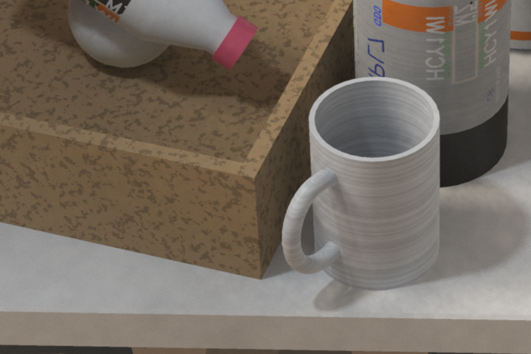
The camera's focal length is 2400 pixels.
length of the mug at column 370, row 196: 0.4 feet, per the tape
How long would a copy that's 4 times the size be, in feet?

1.6 feet

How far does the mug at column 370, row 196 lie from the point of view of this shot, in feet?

approx. 4.4 feet

